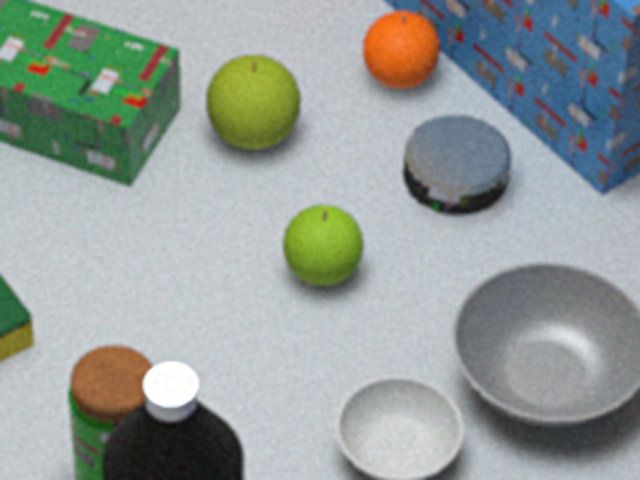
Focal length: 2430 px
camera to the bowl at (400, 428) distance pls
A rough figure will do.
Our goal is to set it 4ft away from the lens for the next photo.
Roughly 6ft.
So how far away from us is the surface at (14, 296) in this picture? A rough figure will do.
Roughly 6ft.
